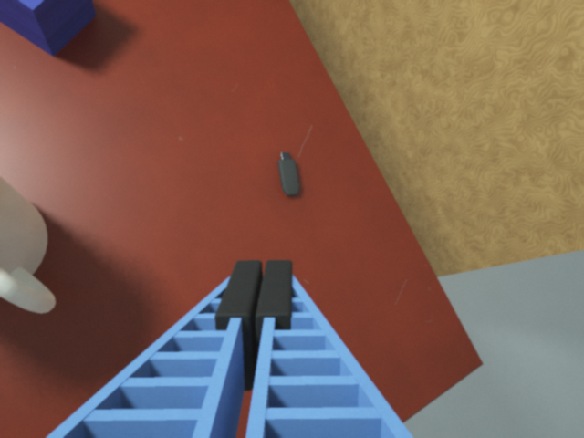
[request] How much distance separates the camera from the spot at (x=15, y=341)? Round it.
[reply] 11 inches.
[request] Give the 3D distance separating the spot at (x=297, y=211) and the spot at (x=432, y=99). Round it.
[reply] Just about 18 inches.
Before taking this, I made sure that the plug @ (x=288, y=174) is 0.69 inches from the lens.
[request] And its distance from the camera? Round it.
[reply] About 13 inches, going by the photo. Is 0.69 inches a typo?
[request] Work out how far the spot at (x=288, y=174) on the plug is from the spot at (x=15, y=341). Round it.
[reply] I get 9 inches.
